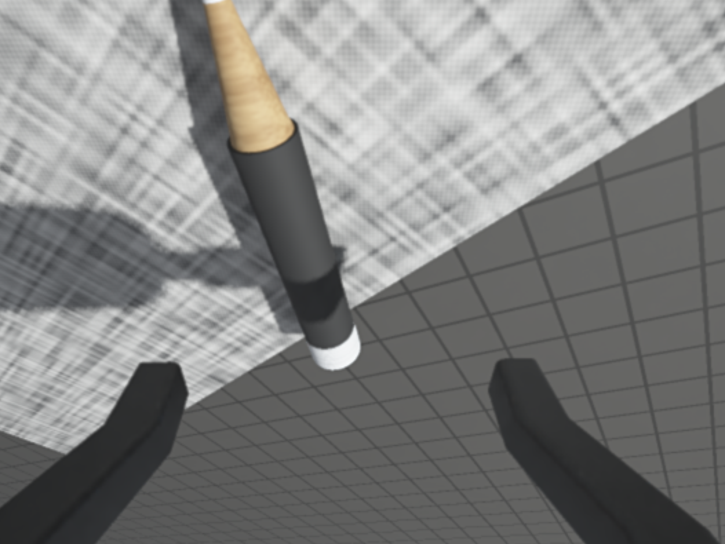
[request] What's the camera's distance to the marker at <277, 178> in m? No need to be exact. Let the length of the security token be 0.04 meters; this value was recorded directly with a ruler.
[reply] 0.11
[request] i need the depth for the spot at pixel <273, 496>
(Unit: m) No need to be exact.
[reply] 0.33
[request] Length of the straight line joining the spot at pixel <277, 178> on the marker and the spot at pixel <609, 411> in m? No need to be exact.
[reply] 0.19
